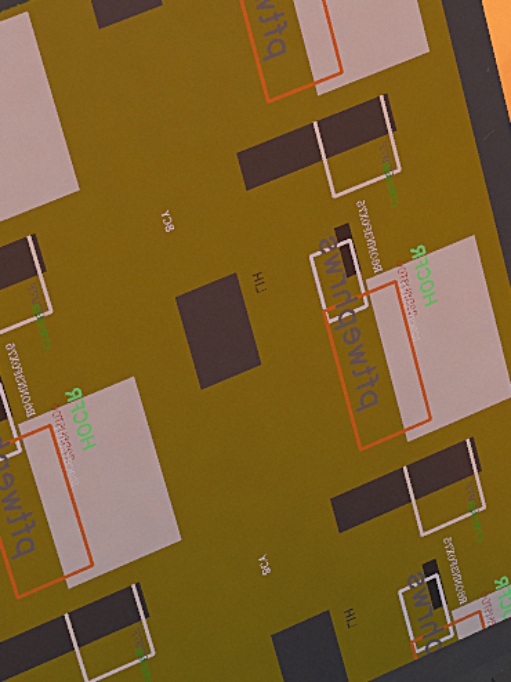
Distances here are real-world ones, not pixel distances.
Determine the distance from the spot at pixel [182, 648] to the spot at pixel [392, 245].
3.7 inches
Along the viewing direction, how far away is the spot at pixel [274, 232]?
29.3 inches
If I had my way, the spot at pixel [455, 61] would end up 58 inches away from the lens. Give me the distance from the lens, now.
29.5 inches
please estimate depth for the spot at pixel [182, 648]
30 inches
